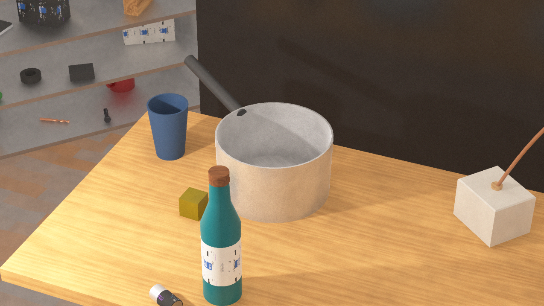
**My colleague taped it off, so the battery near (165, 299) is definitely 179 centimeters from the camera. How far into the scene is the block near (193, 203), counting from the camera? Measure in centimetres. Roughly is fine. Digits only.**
199

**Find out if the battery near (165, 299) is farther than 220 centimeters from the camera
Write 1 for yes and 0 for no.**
0

